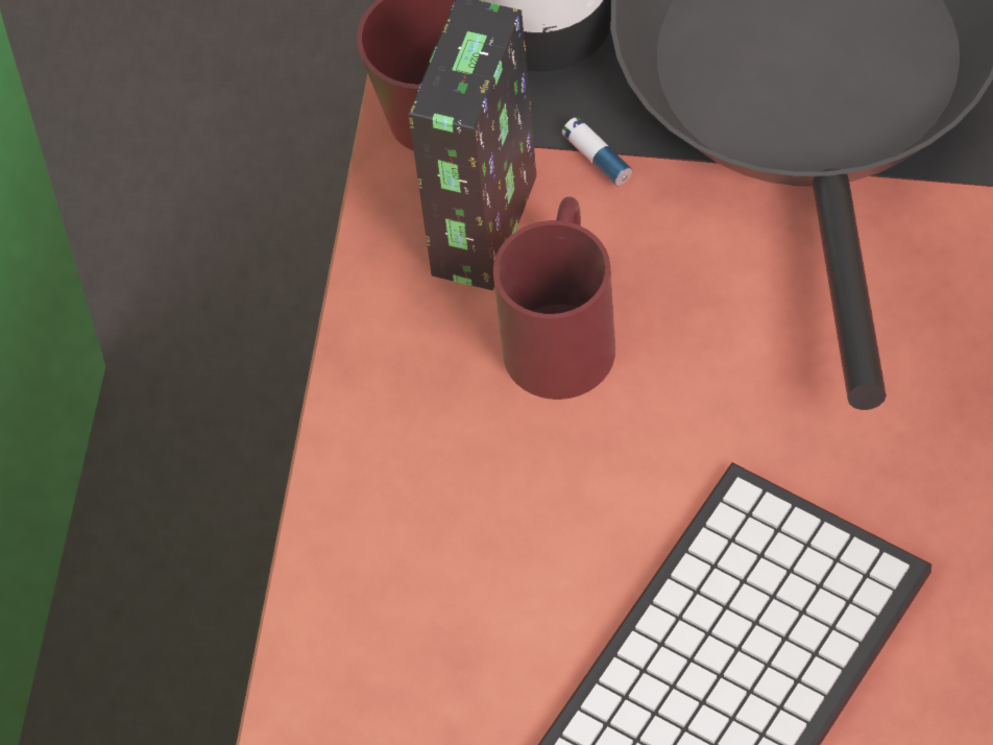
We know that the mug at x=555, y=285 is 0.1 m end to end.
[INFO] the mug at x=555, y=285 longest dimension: 0.1 m.
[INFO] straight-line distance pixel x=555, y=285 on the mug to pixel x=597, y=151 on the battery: 0.1 m.
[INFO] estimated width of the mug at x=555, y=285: 0.06 m.
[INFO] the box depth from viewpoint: 1.86 m.
